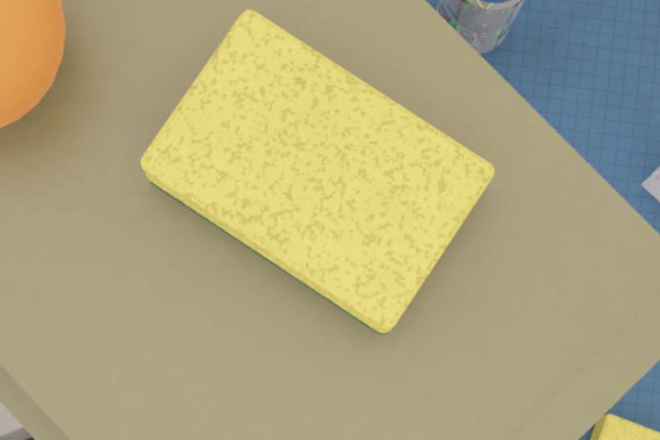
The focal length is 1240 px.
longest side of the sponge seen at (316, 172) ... 4.1 in.
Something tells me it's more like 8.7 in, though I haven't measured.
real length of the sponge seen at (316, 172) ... 4.1 in.
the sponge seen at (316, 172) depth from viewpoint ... 16.7 in.
